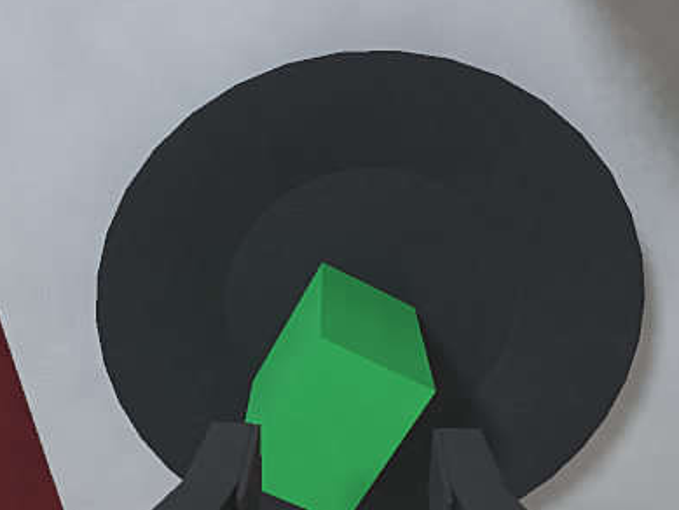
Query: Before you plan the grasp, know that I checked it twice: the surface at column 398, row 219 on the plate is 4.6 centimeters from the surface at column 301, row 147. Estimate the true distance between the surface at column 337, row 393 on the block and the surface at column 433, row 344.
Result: 7.2 centimeters
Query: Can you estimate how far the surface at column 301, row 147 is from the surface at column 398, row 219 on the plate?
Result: 4.6 centimeters
